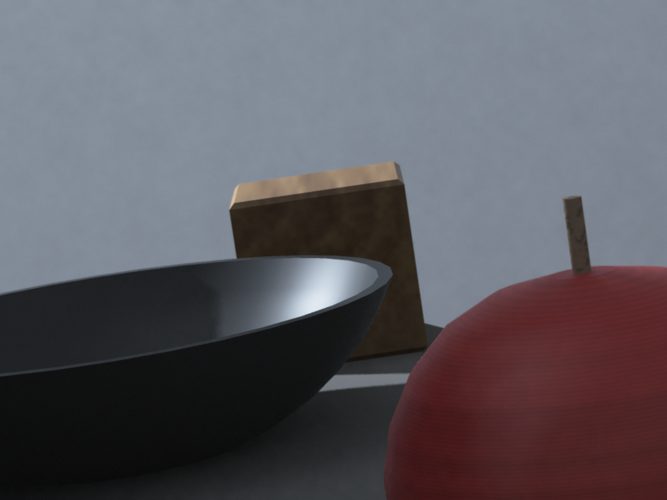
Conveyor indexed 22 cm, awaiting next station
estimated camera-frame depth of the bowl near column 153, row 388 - 52.1 cm
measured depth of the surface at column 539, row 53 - 355.6 cm
